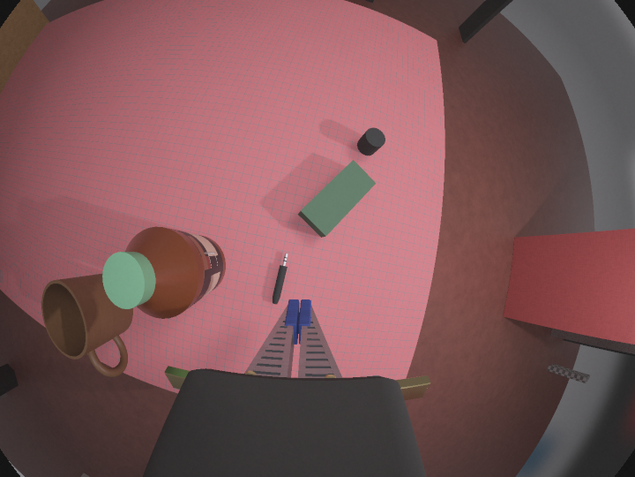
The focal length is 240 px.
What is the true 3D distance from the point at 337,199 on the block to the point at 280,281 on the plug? My estimate is 104 mm.
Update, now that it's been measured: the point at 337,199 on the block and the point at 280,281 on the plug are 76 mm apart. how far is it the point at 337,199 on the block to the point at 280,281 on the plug You said it's 76 mm.
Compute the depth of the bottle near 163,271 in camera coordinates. It's 85 mm away.
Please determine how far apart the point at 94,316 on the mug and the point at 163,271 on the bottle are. Straight line: 94 mm.
